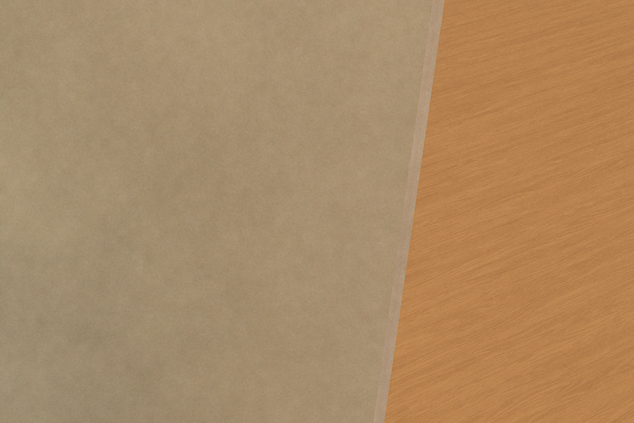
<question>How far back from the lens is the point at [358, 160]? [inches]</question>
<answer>22.6 inches</answer>
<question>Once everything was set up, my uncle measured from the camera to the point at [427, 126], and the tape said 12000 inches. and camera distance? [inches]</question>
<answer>About 119.5 inches, going by the photo. Is 12000 inches a typo?</answer>
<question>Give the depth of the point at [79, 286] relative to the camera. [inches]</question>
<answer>23.4 inches</answer>
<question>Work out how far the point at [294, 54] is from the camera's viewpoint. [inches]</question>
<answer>22 inches</answer>
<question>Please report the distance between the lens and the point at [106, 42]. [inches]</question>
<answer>22.1 inches</answer>
